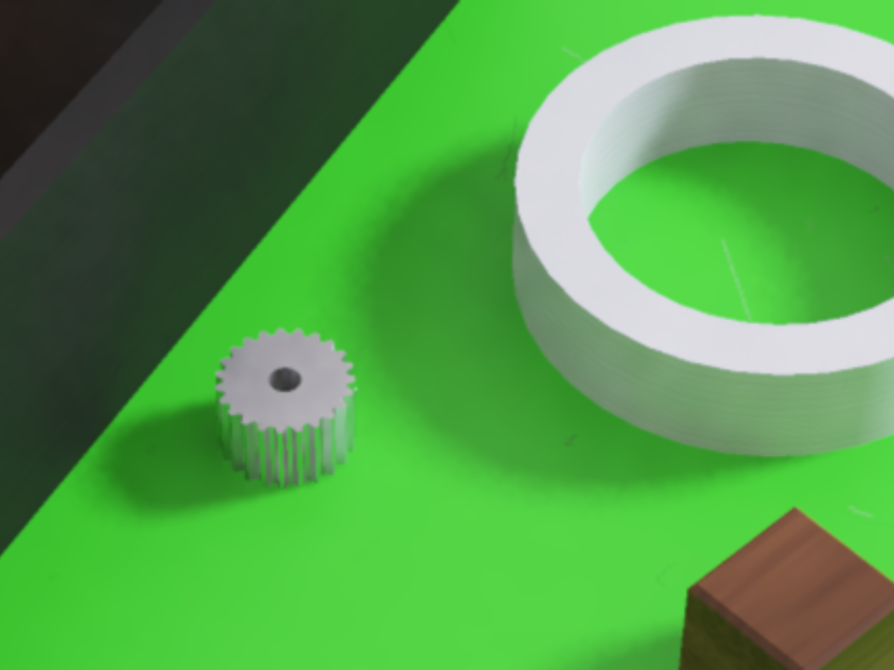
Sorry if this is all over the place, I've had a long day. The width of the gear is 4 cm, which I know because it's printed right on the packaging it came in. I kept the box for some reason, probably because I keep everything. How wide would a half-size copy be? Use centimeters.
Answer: 2 centimeters
